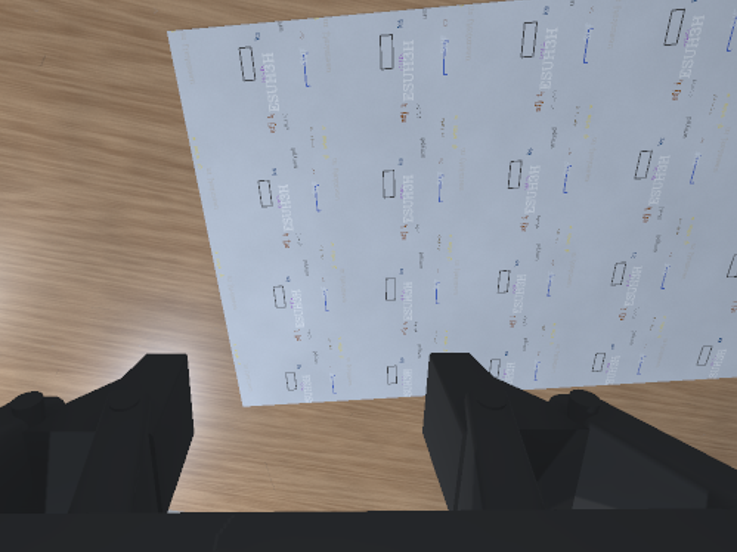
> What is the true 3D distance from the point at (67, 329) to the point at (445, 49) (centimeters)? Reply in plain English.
Between the point at (67, 329) and the point at (445, 49), the distance is 24.1 cm.
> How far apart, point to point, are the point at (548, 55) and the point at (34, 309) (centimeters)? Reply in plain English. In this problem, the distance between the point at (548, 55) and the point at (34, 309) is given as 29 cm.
Measured in 3D, the distance from the point at (548, 55) to the point at (34, 309) is 29 cm.
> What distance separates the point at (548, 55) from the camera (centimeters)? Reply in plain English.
The distance between the lens and the point at (548, 55) is 21.2 cm.
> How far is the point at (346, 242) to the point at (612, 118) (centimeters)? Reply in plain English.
The distance from the point at (346, 242) to the point at (612, 118) is 13.6 cm.
